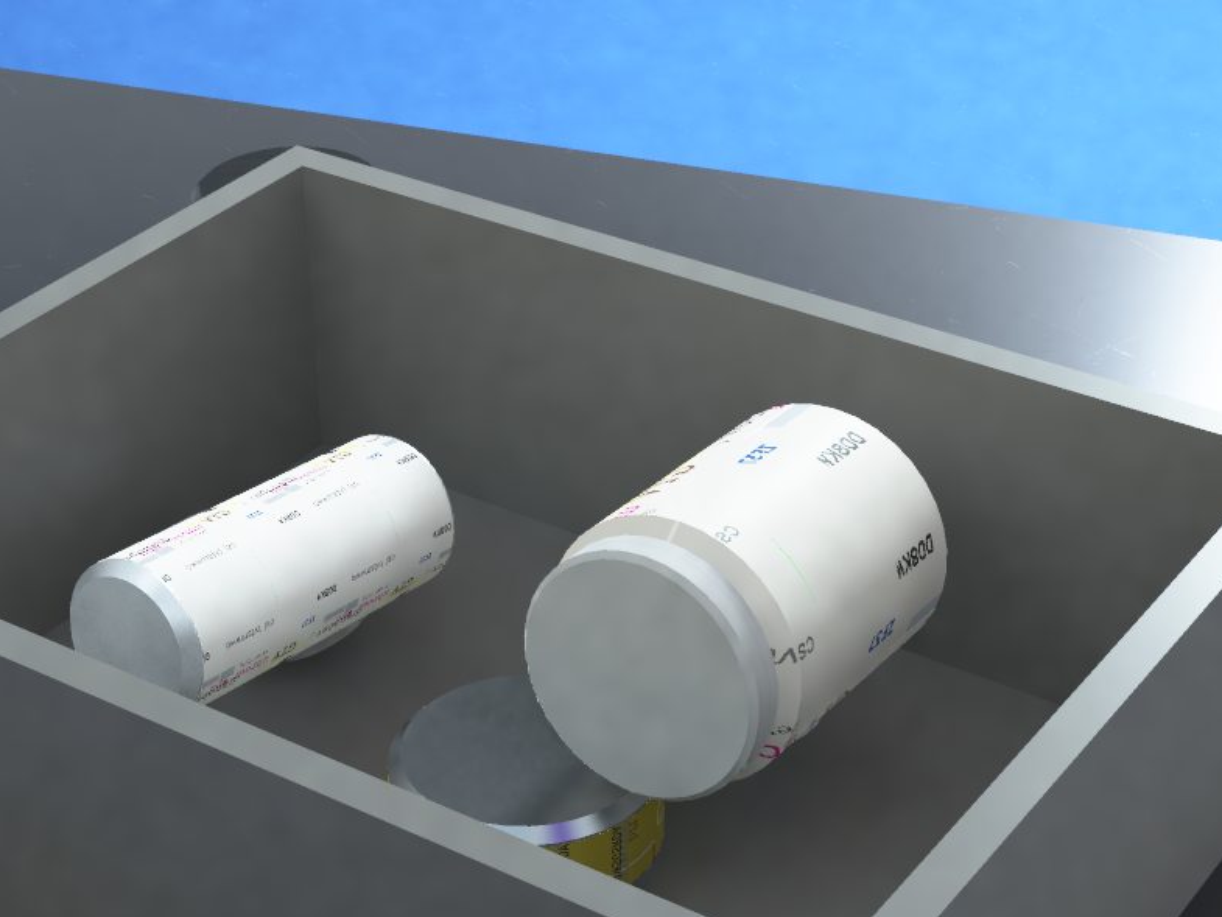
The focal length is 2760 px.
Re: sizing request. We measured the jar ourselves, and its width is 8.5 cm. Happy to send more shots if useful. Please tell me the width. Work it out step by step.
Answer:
True span = 8.5 cm (as stated)
So the width is 8.5 cm.
